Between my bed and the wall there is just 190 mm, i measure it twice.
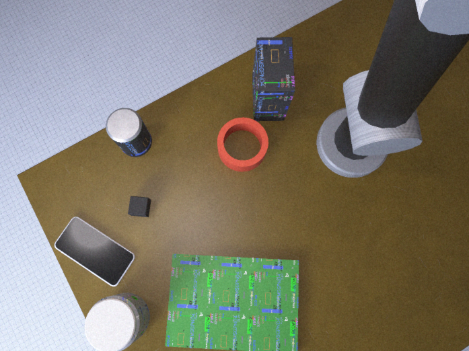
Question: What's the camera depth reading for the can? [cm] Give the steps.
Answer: Physical size ~ 6.1 cm
Opposite edges: (114, 141), (144, 123)
Apparent size = sqrt((144 - 114)**2 + (141 - 123)**2) = 35 px
Focal length ~ 460 px
Distance = focal length * physical size / apparent size = 460 * 6.1 / 35 = 80.2 cm
